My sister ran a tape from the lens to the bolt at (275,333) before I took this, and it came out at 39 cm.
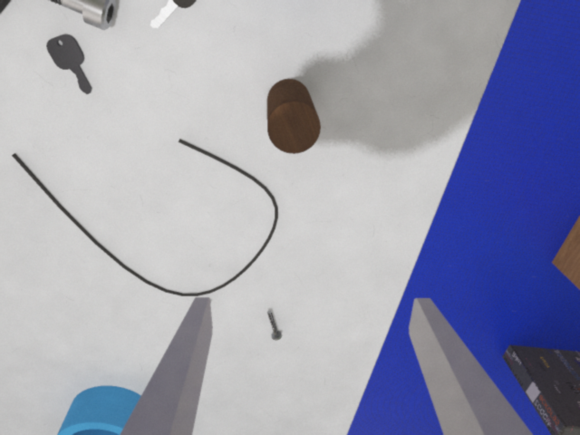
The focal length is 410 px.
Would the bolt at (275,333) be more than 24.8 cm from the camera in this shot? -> Yes
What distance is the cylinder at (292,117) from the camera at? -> 23.3 cm
